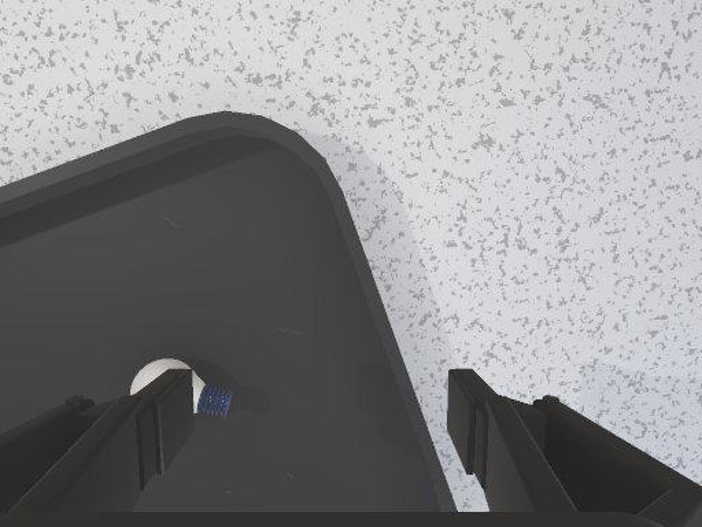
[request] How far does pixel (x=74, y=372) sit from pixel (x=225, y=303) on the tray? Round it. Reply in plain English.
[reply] I'd say 9 centimeters.
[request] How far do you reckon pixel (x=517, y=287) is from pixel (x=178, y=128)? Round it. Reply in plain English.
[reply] Roughly 19 centimeters.
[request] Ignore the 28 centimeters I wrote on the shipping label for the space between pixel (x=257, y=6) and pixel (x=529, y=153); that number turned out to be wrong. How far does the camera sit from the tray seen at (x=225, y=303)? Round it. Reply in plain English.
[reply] I'd say 23 centimeters.
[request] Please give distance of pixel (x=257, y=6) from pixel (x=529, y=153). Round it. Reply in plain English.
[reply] Looks like 16 centimeters.
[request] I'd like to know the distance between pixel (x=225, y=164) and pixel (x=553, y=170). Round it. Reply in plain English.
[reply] 17 centimeters
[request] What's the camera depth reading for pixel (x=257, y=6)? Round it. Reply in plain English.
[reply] I'd estimate 21 centimeters.
